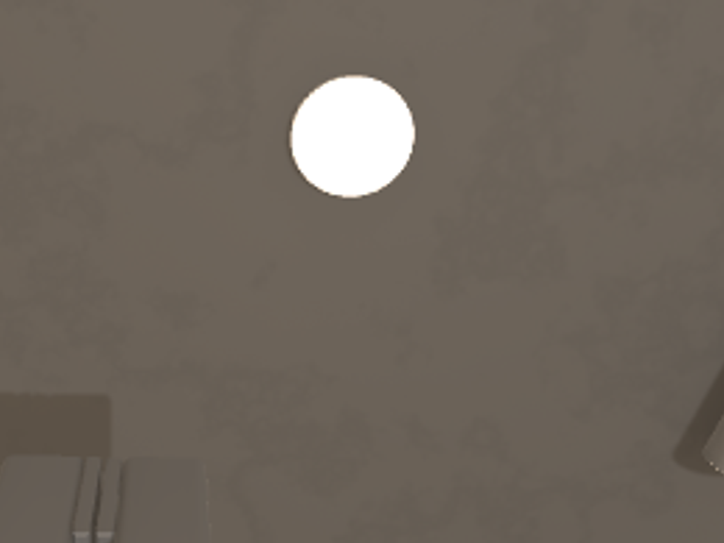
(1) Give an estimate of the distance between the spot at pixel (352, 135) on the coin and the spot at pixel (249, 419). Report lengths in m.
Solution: 0.064
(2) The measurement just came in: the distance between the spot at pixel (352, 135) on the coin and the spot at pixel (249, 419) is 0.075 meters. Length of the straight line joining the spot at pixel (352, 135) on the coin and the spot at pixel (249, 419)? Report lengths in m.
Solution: 0.075
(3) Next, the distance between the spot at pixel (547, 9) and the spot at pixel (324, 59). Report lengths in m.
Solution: 0.049
